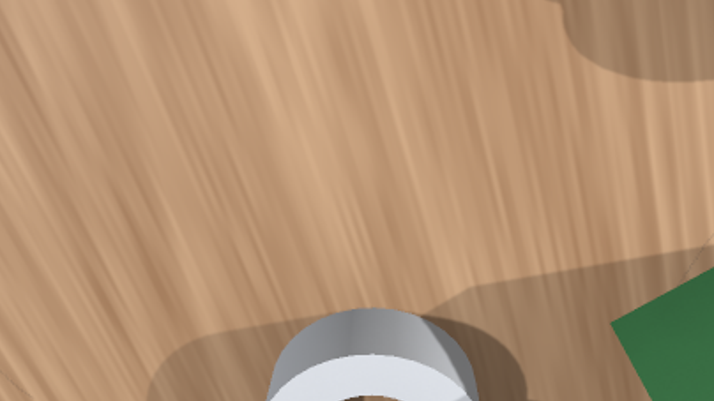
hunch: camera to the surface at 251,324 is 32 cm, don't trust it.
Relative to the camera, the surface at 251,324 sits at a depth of 17 cm.
